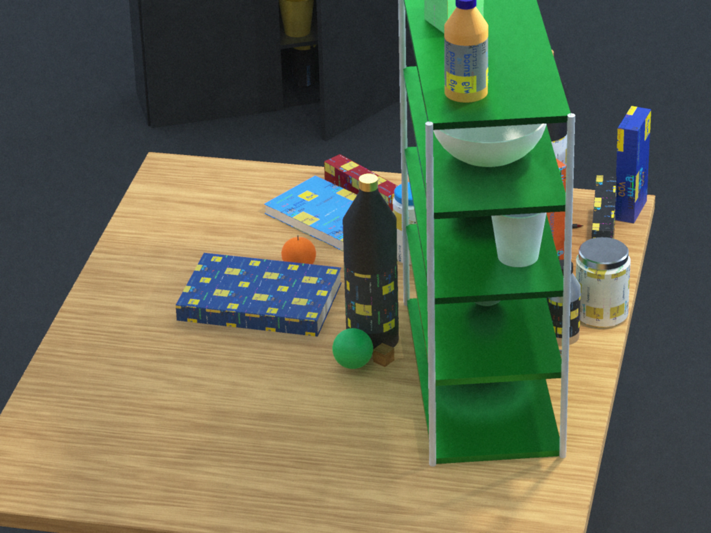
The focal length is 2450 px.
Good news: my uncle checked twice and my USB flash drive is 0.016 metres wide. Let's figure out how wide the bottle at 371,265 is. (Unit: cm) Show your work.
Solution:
Depth ~ 397.5 cm
Opposite edges: (344, 262), (397, 260)
Size in pixels = sqrt((397 - 344)**2 + (262 - 260)**2) = 53 px
True size = depth * size in pixels / focal length = 397.5 * 53 / 2450 = 8.6 cm
